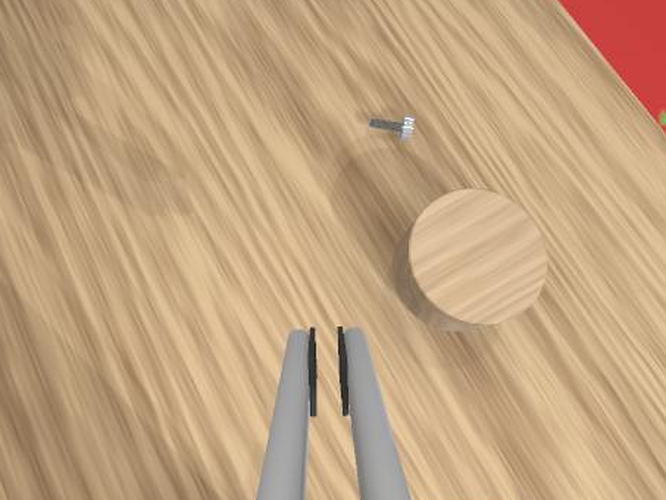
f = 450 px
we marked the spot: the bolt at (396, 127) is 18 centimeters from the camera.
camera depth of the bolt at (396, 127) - 18 centimeters
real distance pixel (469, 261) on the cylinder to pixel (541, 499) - 8.5 centimeters
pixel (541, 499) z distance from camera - 15.3 centimeters
